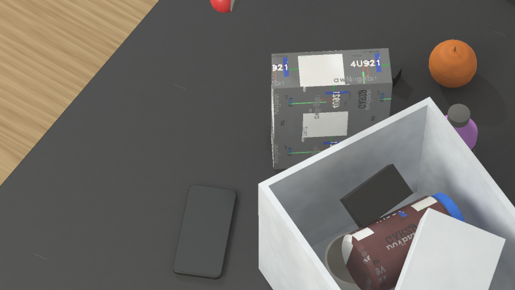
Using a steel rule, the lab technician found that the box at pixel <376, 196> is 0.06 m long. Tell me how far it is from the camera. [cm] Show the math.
True size = 6.0 cm (as stated)
Edges: (350, 215), (402, 177)
Apparent size = sqrt((402 - 350)**2 + (215 - 177)**2) = 64 px
Focal length ~ 2050 px
Distance from the camera = focal length * true size / apparent size = 2050 * 6.0 / 64 = 192.2 cm
